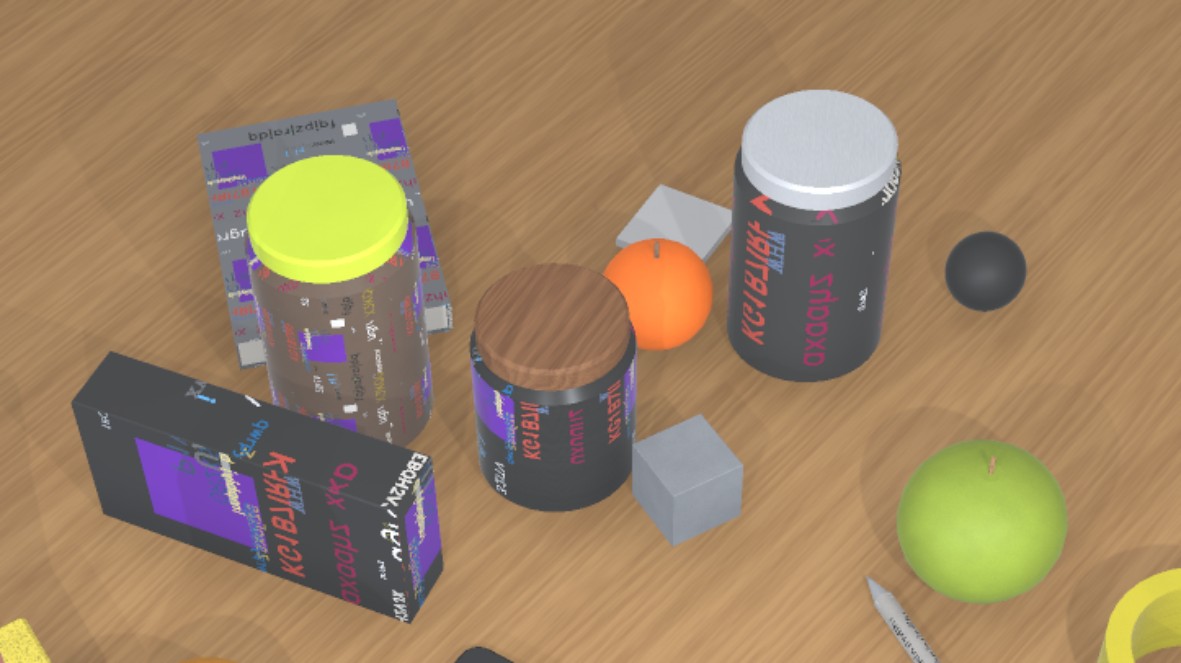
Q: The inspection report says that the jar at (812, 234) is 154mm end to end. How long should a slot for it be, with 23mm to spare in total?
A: 177mm
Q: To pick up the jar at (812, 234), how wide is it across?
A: ~80mm
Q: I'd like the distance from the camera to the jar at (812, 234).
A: ~1118mm
